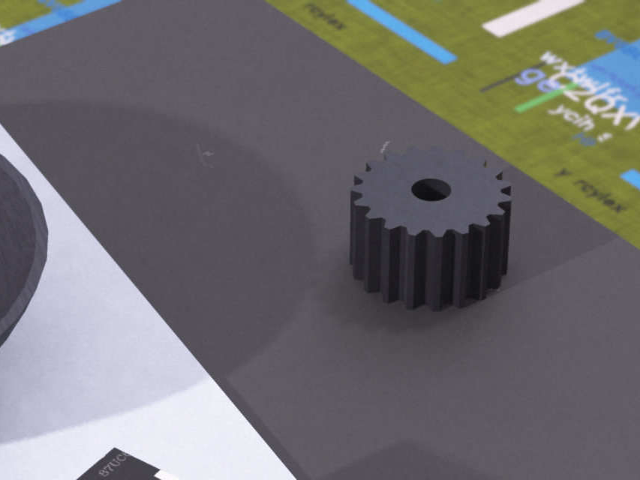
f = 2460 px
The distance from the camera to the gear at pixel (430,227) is 62.4 centimetres.
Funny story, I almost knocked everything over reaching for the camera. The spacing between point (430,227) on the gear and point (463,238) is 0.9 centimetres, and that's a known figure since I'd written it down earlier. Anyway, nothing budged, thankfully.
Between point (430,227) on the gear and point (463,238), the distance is 0.9 centimetres.
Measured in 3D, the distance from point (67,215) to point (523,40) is 168.8 centimetres.
